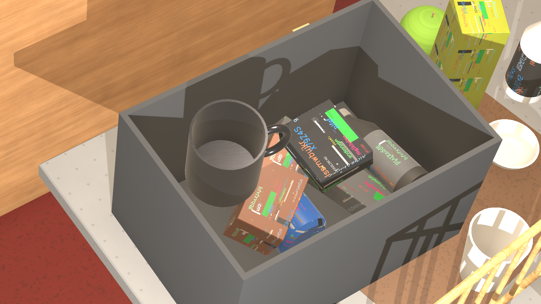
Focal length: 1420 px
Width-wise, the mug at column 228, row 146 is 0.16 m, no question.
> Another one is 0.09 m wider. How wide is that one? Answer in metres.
0.25 m.
